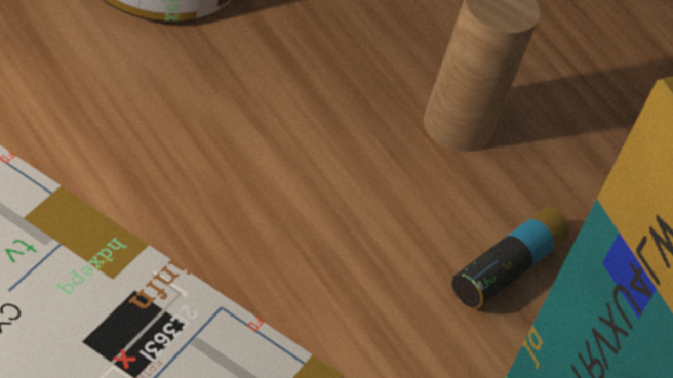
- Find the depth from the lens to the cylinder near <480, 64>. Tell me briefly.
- That's 52.1 cm.
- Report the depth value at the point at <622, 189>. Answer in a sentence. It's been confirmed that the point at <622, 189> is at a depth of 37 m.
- Roughly 37.3 cm. The 37 m figure must have the wrong number or unit.
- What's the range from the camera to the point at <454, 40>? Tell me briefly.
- I'd estimate 52.5 cm.
